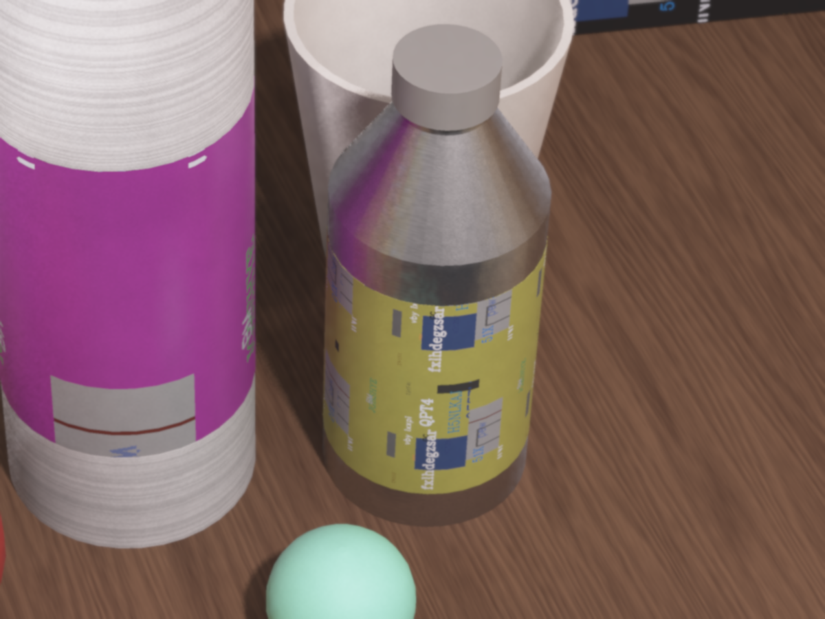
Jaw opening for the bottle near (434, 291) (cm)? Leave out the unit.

6.2

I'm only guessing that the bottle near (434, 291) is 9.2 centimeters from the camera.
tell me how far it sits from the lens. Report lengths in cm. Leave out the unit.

76.8

